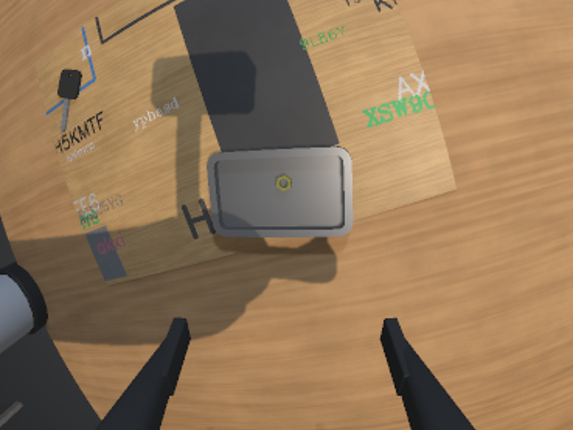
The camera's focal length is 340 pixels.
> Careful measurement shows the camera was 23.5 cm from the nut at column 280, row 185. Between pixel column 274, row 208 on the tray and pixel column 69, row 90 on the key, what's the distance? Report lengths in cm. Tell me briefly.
Straight line: 21.2 cm.
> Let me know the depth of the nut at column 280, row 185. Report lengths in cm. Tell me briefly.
23.5 cm from the camera.
